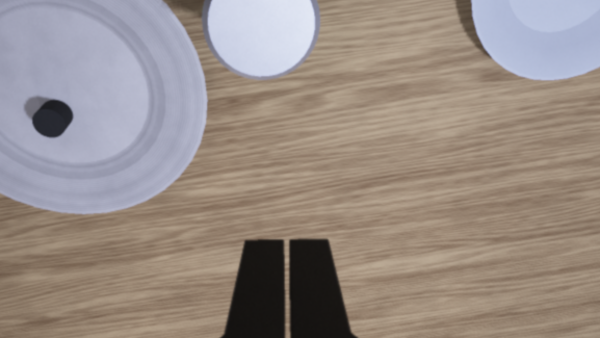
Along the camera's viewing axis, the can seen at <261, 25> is 0.293 metres out.
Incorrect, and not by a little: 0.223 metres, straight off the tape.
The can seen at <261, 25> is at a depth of 0.223 metres.
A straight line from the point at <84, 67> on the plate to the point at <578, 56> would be 0.328 metres long.
